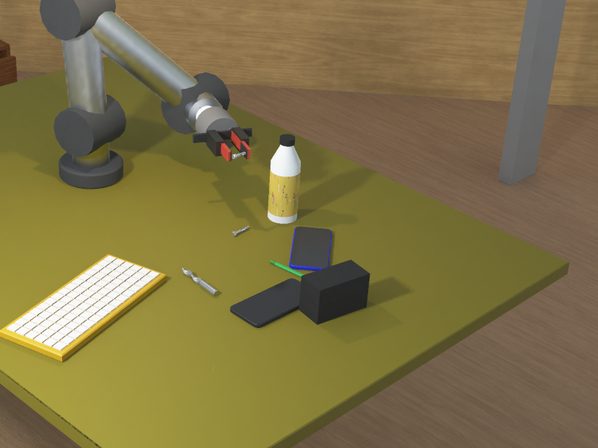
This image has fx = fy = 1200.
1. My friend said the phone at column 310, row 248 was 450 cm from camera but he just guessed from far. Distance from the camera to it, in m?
2.3 metres, roughly.
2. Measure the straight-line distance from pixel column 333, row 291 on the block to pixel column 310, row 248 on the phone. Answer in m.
My estimate is 0.24 metres.
